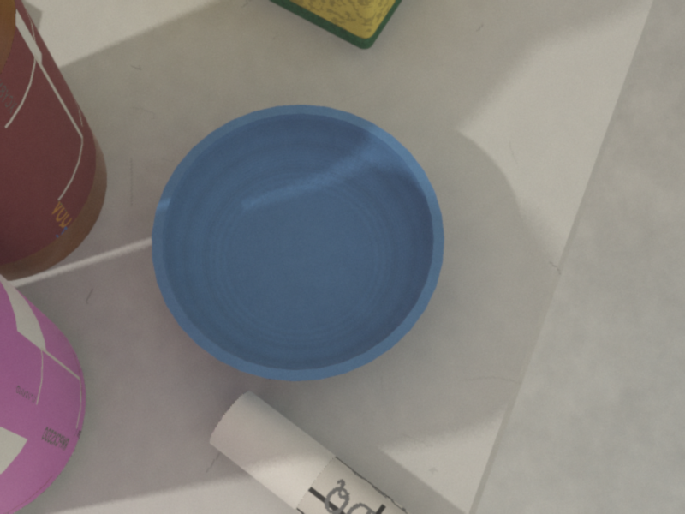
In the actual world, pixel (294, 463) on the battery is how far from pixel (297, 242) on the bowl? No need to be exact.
0.07 m
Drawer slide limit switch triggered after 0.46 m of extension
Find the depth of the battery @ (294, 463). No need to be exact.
0.27 m
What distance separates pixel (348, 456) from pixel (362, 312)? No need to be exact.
0.04 m
